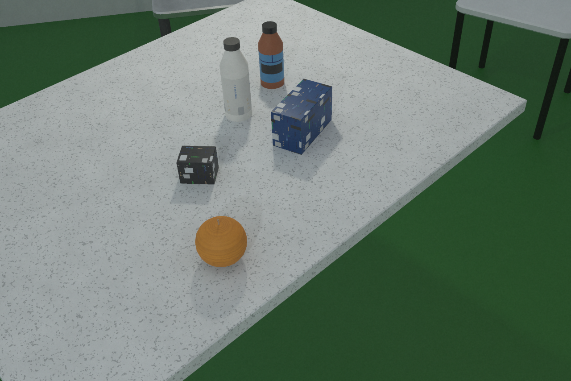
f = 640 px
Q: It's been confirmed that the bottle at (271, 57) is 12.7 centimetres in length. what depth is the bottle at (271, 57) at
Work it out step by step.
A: Actual size = 12.7 cm (your figure)
Edges: (269, 21), (273, 88)
Size in pixels = √((273 − 269)² + (88 − 21)²) = 67 px
Depth = focal length × actual size / size in pixels = 640 × 12.7 / 67 = 121.3 cm
